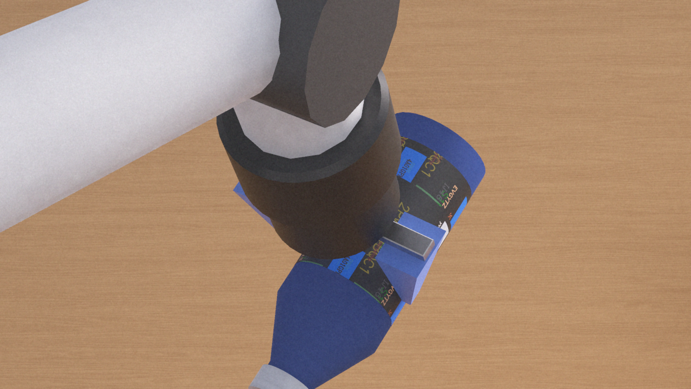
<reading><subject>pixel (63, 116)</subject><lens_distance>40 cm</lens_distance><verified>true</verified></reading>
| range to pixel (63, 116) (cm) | 40 |
